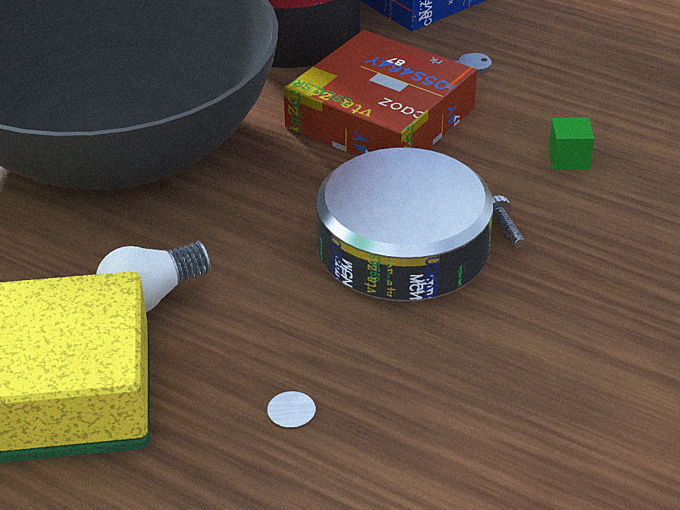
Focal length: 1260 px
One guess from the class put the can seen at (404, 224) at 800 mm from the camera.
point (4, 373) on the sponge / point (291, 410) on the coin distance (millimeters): 120
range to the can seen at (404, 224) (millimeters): 584
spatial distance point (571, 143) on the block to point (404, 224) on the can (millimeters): 131
